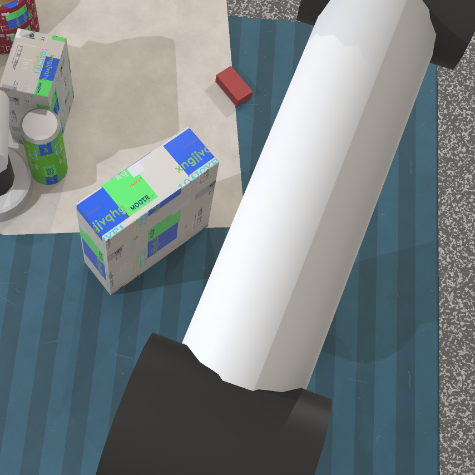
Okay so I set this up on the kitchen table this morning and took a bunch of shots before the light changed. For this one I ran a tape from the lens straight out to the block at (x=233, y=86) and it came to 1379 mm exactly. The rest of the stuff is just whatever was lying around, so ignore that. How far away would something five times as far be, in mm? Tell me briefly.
That comes to 6895 mm.
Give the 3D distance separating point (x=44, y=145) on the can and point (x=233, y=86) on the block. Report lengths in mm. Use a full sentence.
Measured point to point, point (x=44, y=145) on the can and point (x=233, y=86) on the block are 314 mm apart.
